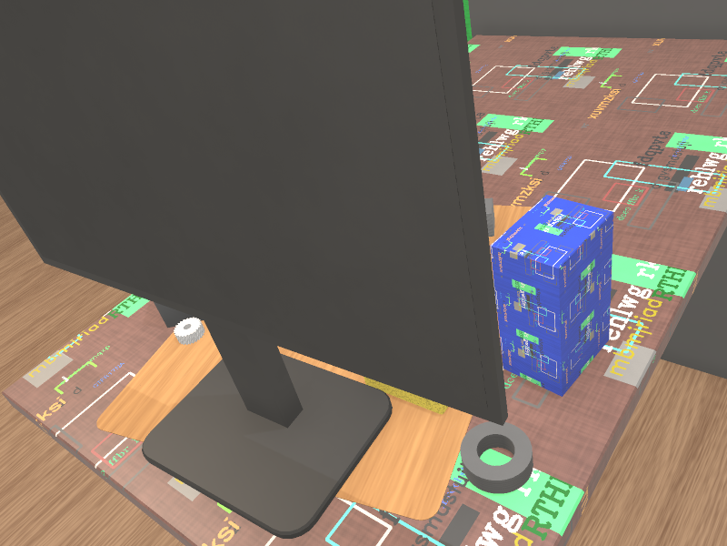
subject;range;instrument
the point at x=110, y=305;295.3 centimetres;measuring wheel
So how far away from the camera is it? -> 295.3 centimetres.
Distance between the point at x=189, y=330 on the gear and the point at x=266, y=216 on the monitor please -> It comes to 50.2 centimetres.
